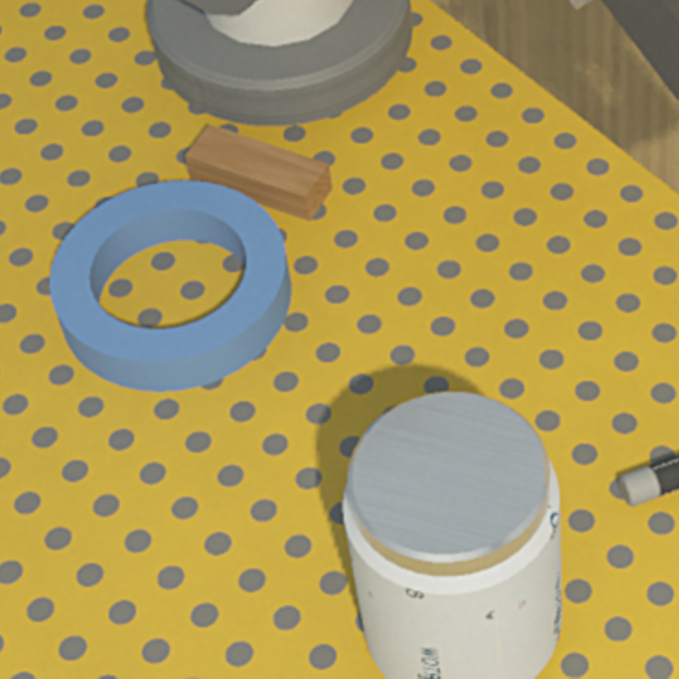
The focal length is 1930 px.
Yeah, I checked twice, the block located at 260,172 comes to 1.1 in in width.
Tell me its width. Using the given value, 1.1 in.
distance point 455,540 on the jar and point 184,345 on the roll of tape I get 9 in.
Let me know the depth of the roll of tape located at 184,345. Depth: 34.8 in.
